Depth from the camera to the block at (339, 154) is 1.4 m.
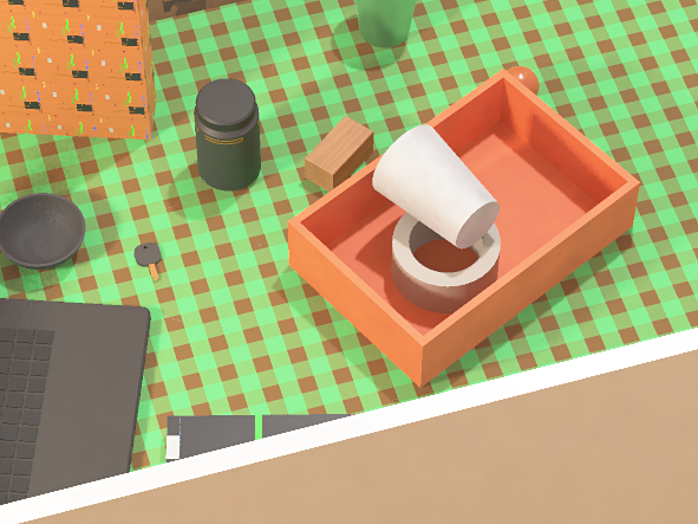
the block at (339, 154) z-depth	1.4 m
